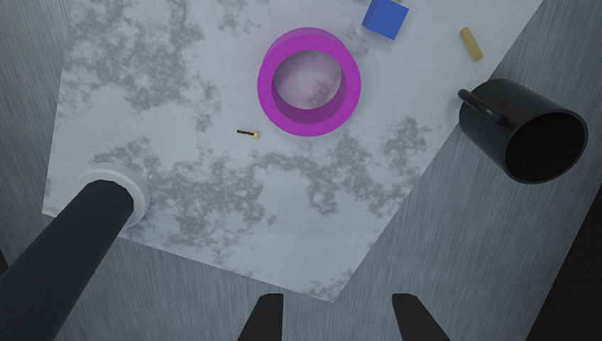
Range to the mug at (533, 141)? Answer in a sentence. The camera depth at the mug at (533, 141) is 41 cm.
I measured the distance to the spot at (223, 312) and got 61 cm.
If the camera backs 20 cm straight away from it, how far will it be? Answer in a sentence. Going by the figure you gave, it's 81 cm.
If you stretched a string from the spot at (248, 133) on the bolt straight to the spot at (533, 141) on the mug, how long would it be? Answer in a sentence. The distance from the spot at (248, 133) on the bolt to the spot at (533, 141) on the mug is 33 cm.
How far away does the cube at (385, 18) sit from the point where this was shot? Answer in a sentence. The cube at (385, 18) is at a depth of 37 cm.
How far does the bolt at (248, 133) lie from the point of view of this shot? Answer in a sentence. The bolt at (248, 133) is at a depth of 45 cm.
